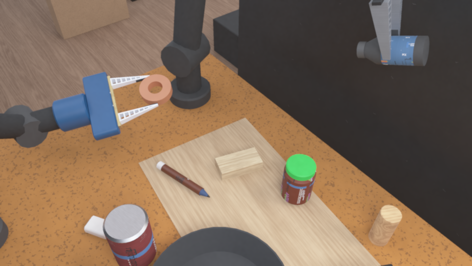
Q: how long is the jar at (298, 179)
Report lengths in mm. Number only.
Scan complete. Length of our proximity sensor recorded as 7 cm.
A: 105
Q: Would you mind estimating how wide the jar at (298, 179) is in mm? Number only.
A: 60
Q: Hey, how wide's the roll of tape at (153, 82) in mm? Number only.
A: 68
